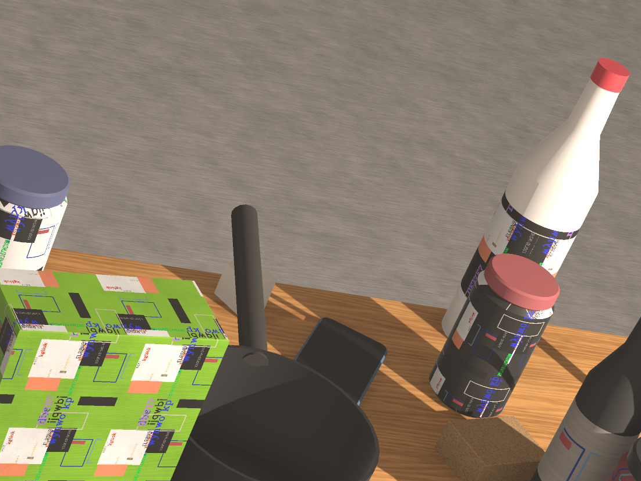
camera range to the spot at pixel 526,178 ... 1.7 metres
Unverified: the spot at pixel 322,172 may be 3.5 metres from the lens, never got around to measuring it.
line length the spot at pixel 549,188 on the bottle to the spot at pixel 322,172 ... 1.7 metres
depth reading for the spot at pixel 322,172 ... 3.4 metres
